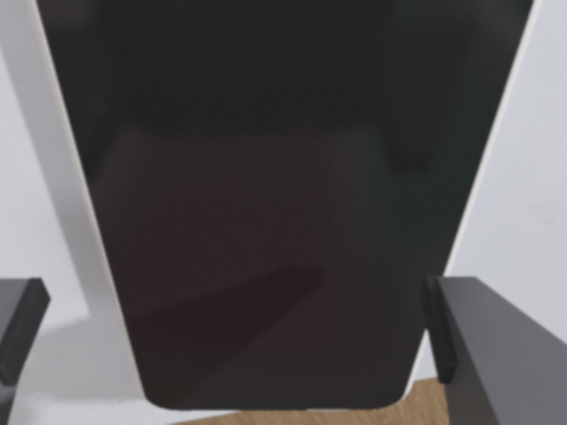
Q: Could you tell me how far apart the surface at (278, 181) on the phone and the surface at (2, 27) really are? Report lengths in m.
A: My estimate is 0.053 m.
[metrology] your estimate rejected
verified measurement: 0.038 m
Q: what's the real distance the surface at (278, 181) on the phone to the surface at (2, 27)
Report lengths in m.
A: You said it's 0.038 m.
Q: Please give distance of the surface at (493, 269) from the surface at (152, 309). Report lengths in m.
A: 0.059 m
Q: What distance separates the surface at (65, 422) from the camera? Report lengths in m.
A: Depth: 0.131 m.
